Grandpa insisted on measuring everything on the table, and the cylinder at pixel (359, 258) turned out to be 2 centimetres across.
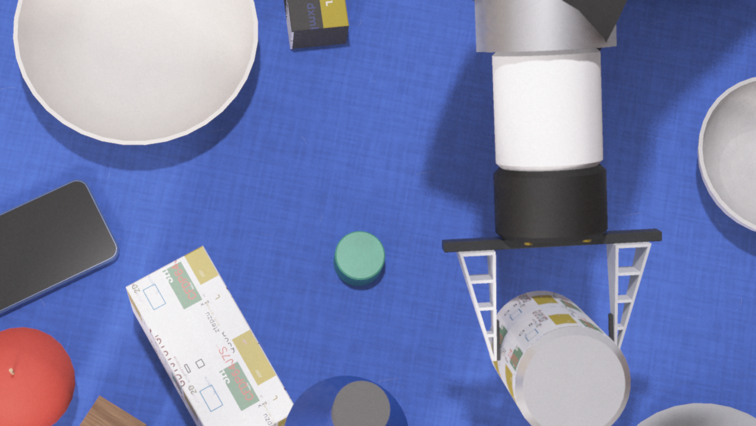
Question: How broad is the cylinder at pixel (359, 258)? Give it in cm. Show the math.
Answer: Actual size = 2.0 cm (from the question)
There's nothing to calculate: the width is 2.0 cm.
